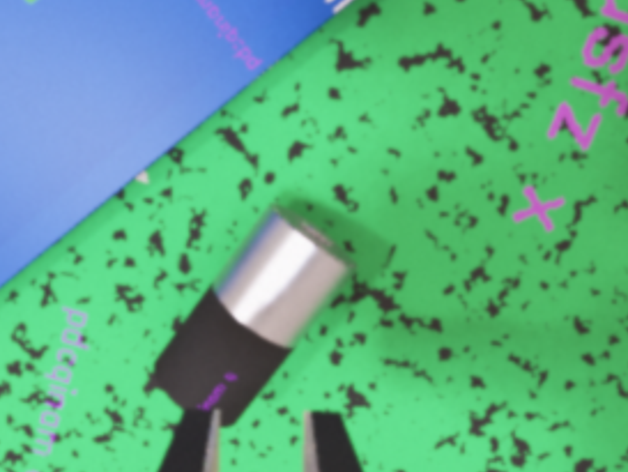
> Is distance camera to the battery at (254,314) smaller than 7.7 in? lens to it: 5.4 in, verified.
Yes.
